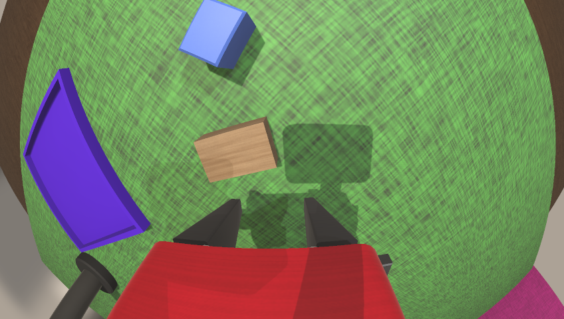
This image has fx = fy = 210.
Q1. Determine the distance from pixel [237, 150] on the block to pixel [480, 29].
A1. Around 22.4 centimetres.

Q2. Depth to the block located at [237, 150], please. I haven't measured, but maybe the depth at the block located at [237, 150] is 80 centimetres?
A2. Maybe 12.5 centimetres.

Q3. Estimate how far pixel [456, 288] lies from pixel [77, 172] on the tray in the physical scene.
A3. The distance is about 58.1 centimetres.

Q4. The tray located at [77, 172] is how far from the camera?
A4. Depth: 15.5 centimetres.

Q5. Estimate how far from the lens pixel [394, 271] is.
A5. That's 19.5 centimetres.

